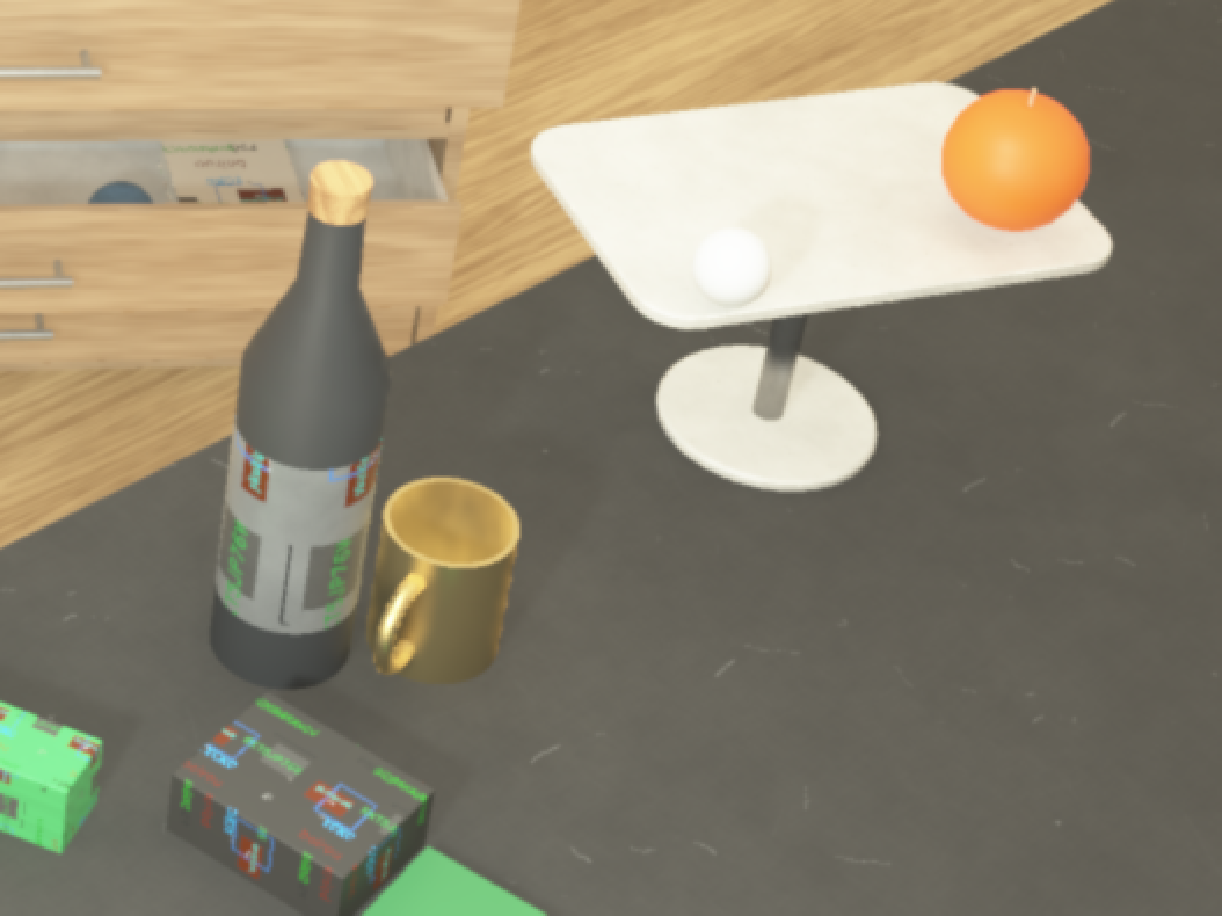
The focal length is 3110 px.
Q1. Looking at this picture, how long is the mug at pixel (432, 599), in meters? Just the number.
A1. 0.11

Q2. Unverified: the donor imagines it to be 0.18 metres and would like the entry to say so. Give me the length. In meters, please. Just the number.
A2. 0.11

